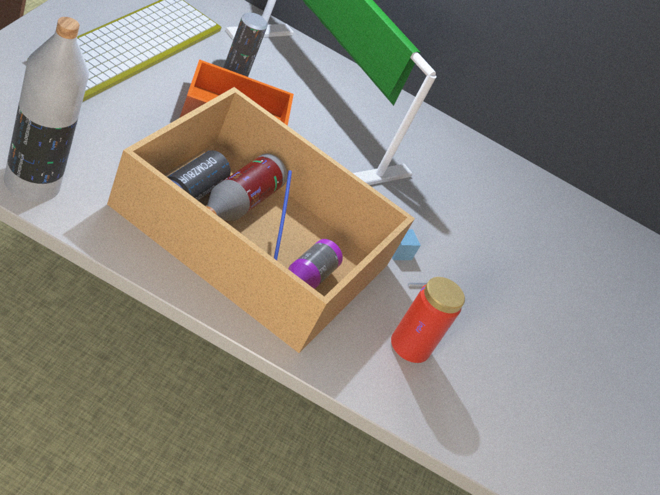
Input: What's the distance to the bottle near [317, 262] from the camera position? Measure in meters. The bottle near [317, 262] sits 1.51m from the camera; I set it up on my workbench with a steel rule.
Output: The bottle near [317, 262] is at a depth of 1.51m.
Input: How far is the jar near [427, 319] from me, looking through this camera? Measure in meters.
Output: The distance between the lens and the jar near [427, 319] is 1.45m.
